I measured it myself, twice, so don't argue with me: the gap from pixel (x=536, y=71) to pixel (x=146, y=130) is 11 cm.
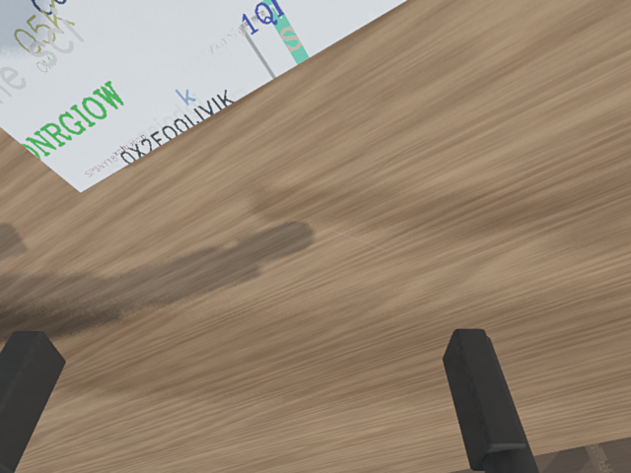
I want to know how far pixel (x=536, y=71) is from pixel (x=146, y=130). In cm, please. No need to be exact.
11 cm.
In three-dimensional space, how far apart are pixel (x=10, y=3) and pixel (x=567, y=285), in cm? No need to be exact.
Roughly 21 cm.
